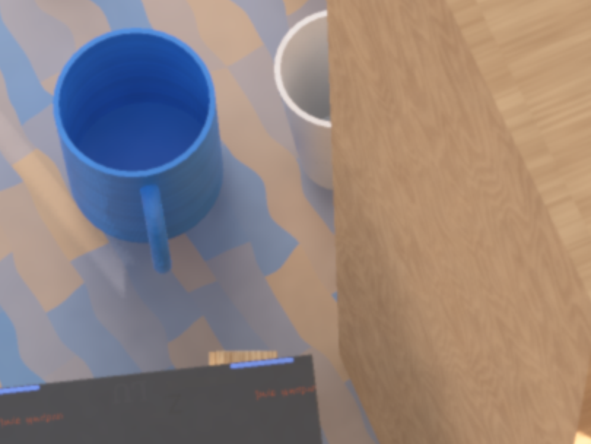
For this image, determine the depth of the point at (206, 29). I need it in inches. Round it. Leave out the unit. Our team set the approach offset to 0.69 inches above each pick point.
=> 75
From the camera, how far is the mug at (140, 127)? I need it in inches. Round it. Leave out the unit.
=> 74
